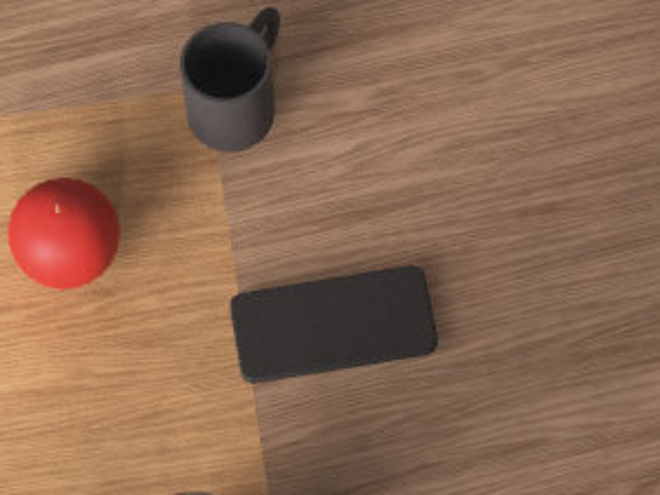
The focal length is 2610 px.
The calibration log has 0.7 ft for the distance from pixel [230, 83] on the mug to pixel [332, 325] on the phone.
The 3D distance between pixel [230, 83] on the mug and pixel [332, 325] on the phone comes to 0.7 ft.
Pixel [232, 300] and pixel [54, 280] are 0.4 ft apart.
